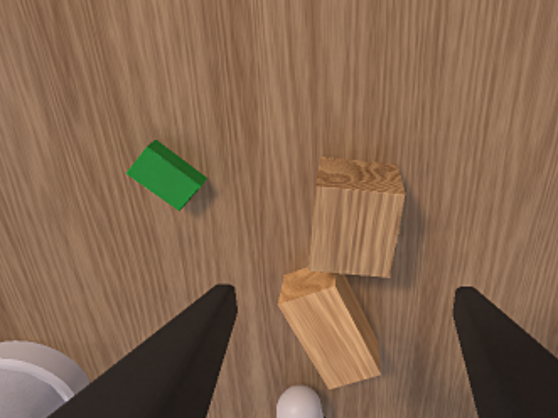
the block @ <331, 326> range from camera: 11.2 inches
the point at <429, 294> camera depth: 11.7 inches
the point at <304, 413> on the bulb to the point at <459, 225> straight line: 7.4 inches
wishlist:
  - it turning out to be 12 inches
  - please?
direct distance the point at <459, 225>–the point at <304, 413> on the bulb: 7.4 inches
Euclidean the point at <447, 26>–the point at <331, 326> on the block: 7.9 inches
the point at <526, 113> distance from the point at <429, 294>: 5.7 inches
